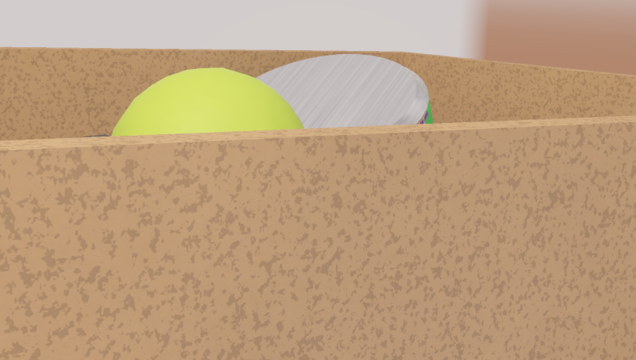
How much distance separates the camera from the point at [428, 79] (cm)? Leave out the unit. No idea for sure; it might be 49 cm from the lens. 53.8
